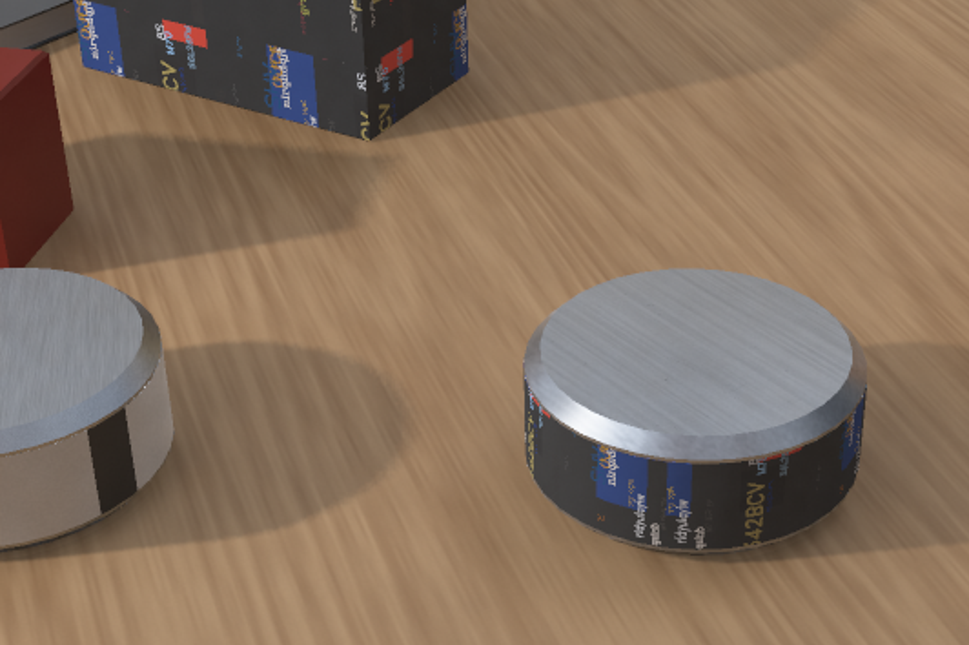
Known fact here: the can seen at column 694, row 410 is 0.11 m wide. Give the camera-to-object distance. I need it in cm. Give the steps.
True size = 11.0 cm (your figure)
Endpoints: (525, 411), (864, 411)
Size in the image = 864 - 525 = 339 px
Focal length ~ 1920 px
Distance from the camera = focal length * true size / size in the image = 1920 * 11.0 / 339 = 62.3 cm
